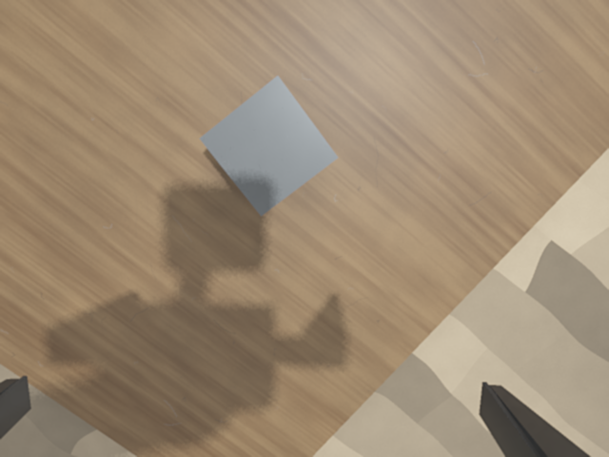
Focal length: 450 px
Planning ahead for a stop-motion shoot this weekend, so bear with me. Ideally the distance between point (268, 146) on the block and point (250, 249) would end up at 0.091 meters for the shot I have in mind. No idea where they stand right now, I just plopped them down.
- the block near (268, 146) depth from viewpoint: 0.199 meters
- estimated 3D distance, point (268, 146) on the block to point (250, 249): 0.075 meters
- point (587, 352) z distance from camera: 0.273 meters
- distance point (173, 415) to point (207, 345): 0.052 meters
